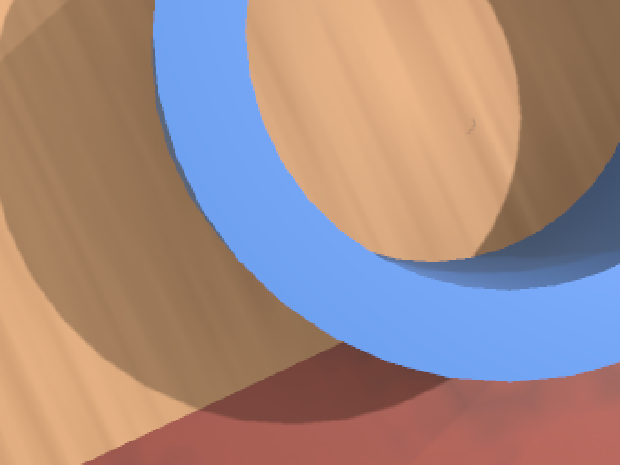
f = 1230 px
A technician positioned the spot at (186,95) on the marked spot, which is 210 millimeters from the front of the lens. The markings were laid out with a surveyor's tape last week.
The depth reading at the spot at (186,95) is 210 millimeters.
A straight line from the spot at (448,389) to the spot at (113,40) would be 107 millimeters long.
